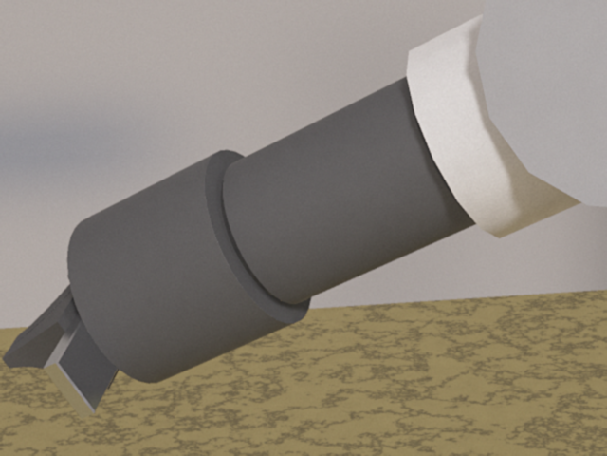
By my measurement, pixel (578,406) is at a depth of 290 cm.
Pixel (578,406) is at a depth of 290 cm.
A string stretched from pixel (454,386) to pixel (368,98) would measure 275 cm.
